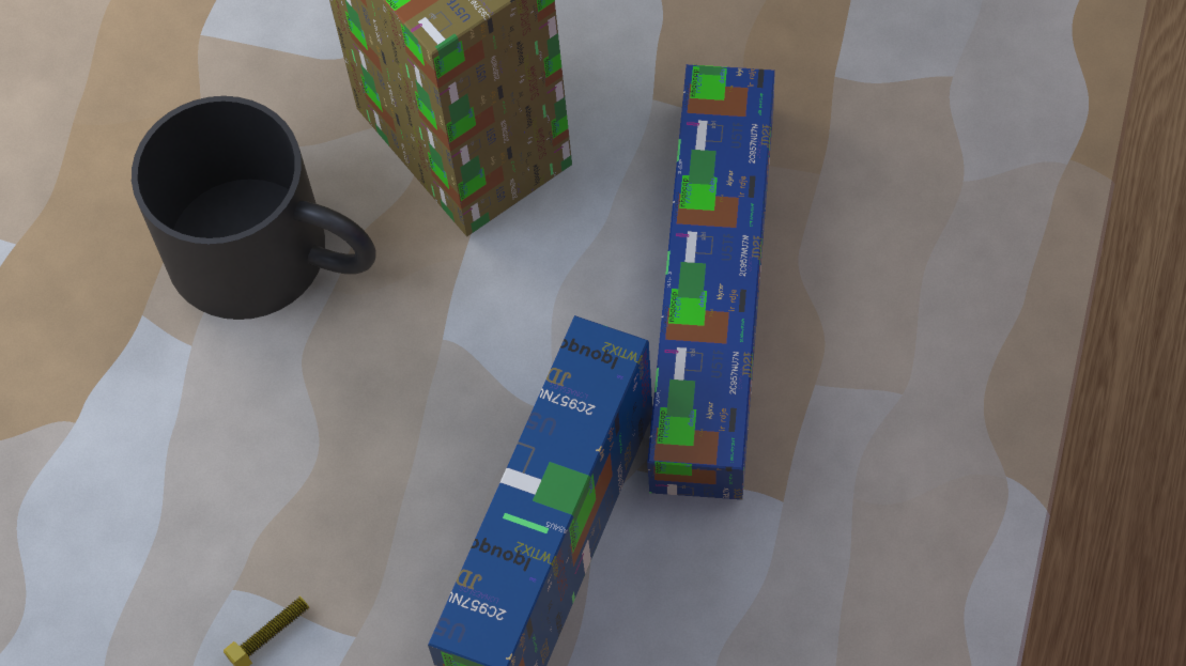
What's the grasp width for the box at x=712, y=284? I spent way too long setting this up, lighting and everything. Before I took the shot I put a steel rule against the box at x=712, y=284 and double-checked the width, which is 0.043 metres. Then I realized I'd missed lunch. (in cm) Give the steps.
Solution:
Real size = 4.3 cm (your figure)
Answer: 4.3 cm
